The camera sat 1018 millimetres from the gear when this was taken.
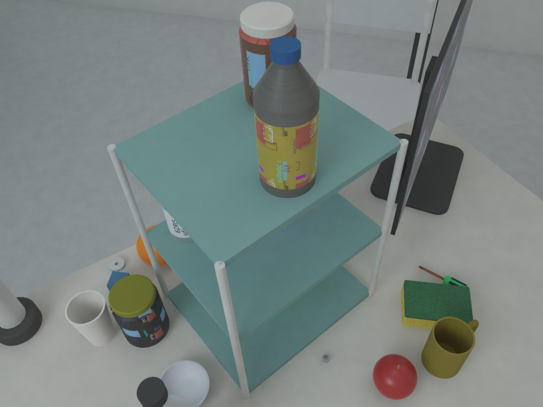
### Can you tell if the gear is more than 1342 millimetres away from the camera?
no

